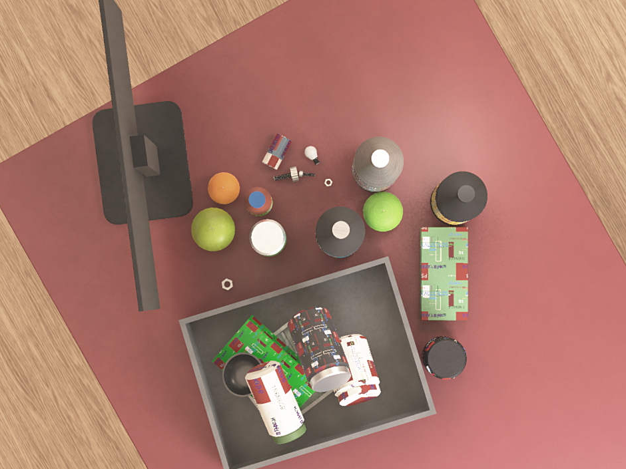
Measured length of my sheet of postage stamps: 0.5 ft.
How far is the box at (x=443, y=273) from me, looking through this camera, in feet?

~11.8 ft

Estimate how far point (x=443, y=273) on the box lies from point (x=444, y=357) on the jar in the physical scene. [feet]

~0.6 ft

